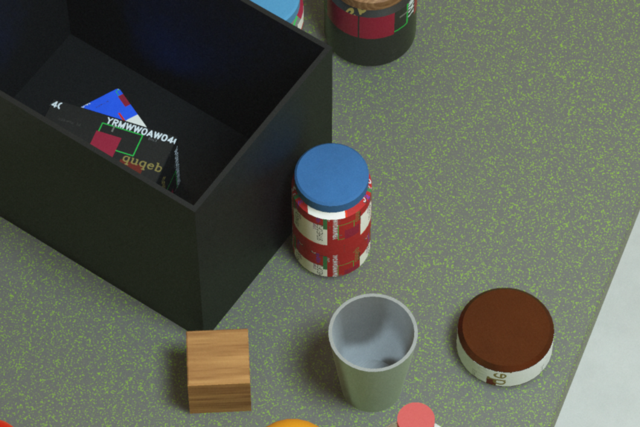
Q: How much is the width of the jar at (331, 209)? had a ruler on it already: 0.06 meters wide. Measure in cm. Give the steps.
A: Actual span = 6.0 cm (your figure)
No estimate is needed, so the answer is 6.0 cm.
